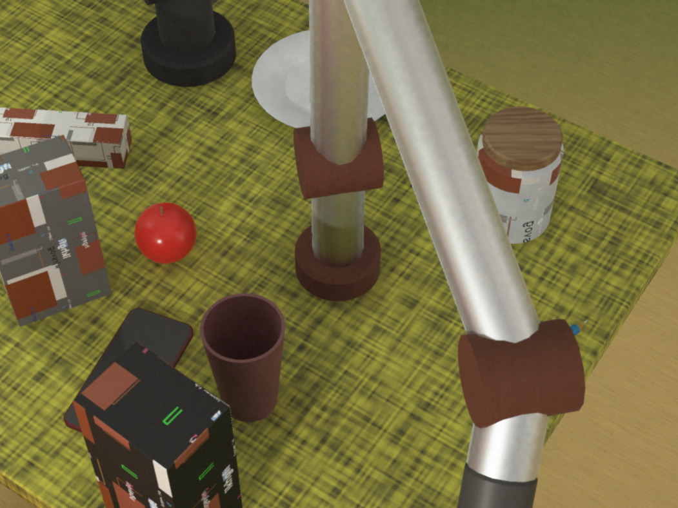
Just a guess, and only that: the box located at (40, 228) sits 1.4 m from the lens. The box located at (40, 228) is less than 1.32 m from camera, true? Yes
